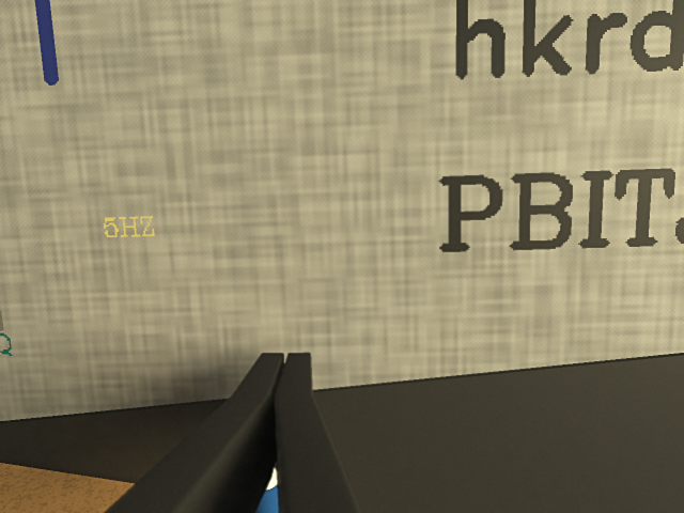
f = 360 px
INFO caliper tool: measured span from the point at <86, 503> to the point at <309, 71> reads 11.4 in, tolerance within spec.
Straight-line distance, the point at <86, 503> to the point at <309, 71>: 11.4 in.
